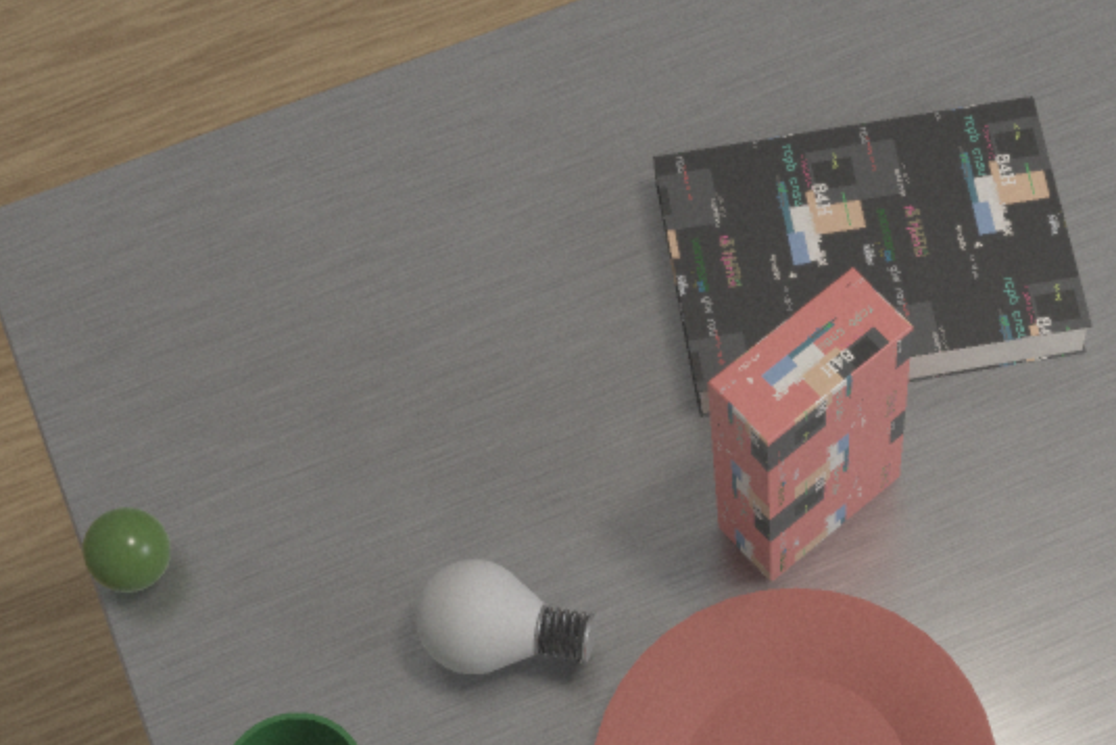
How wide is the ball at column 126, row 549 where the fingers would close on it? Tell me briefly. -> 0.04 m or so.
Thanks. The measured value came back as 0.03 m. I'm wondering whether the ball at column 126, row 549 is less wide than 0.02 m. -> nope
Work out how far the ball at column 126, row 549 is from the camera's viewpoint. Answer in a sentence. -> The camera is 0.91 m from the ball at column 126, row 549.
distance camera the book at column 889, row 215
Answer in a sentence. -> It's 0.97 m away.
